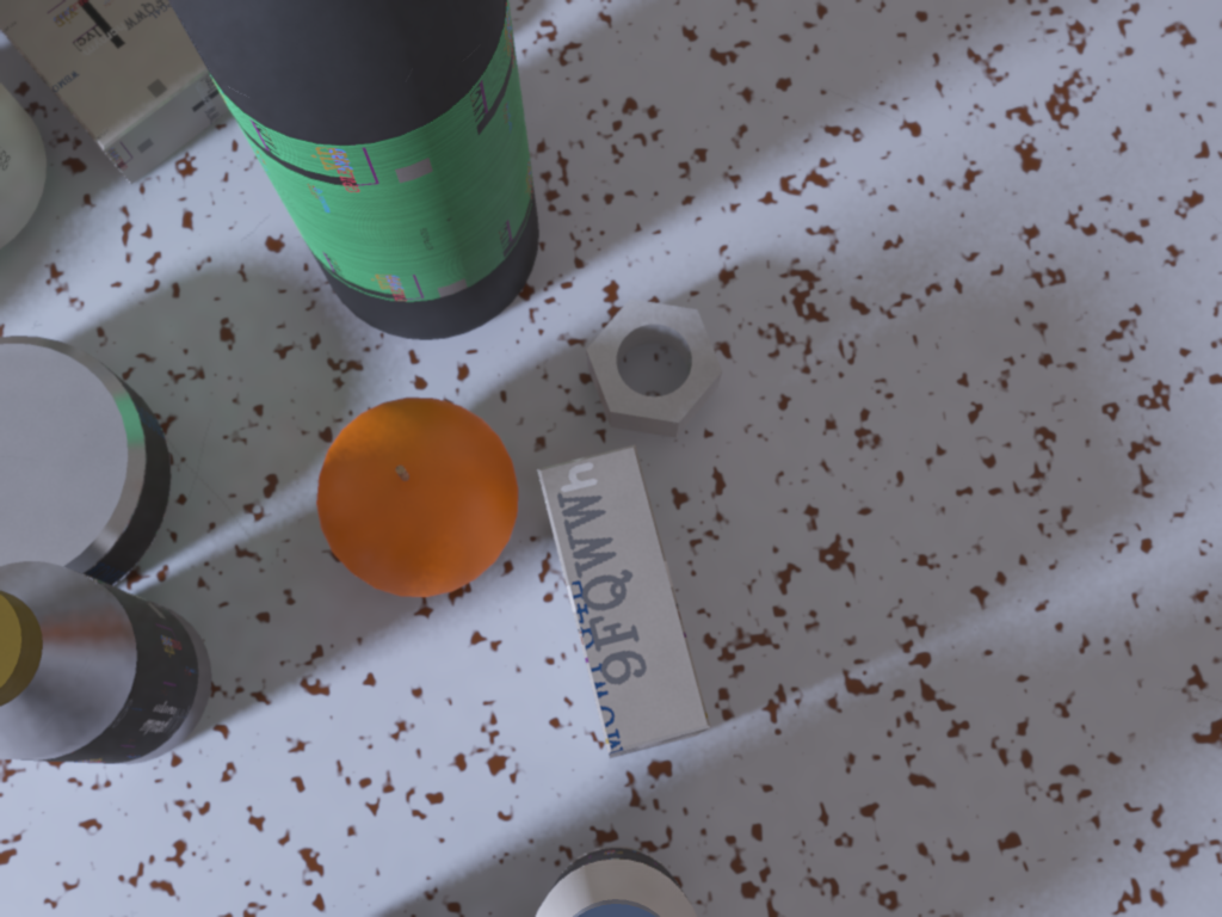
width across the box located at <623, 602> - 3cm
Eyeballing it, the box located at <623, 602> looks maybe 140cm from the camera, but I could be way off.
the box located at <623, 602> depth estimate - 39cm
